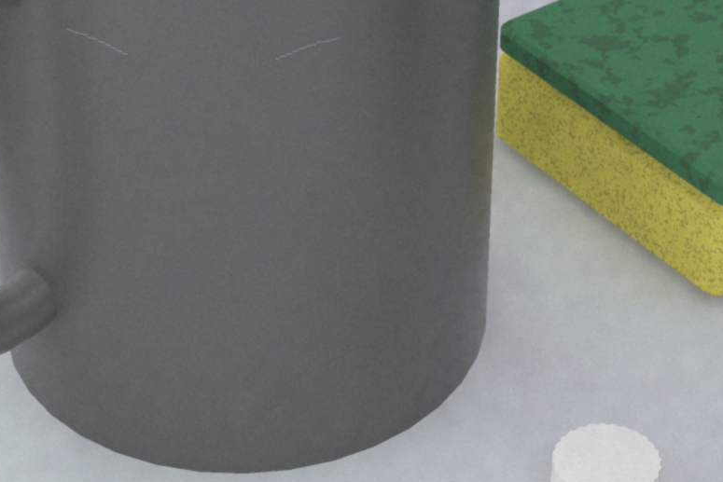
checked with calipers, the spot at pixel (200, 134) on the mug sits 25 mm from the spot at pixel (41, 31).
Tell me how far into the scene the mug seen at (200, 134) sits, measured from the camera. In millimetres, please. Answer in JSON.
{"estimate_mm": 302}
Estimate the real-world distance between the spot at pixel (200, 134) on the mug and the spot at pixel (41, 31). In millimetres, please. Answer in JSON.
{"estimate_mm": 25}
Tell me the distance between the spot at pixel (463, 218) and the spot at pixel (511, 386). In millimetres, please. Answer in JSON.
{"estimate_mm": 34}
